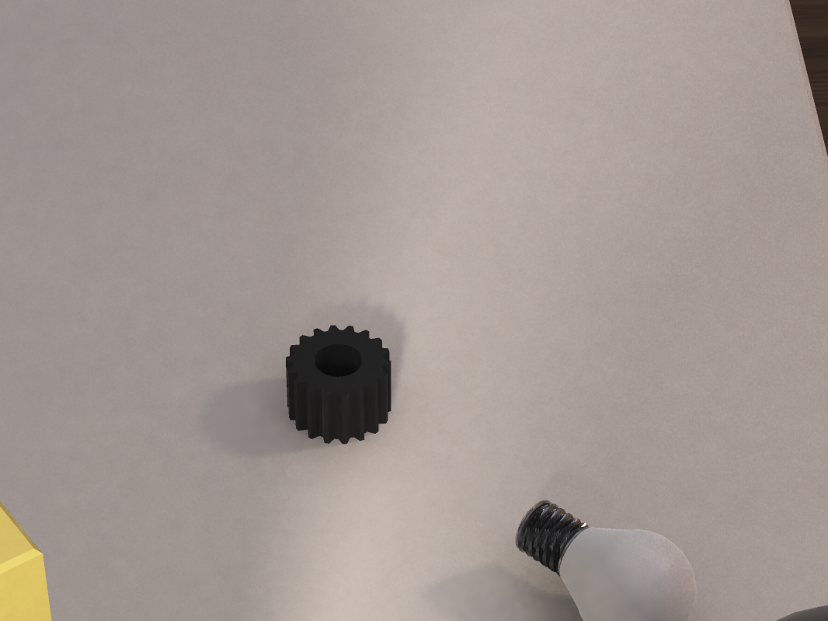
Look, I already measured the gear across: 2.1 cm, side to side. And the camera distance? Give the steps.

Physical size ≈ 2.1 cm (as stated)
Endpoints: (287, 384), (391, 384)
Size in the image = 391 - 287 = 104 px
Focal length ≈ 2620 px
Depth = focal length * physical size / size in the image = 2620 * 2.1 / 104 = 52.9 cm
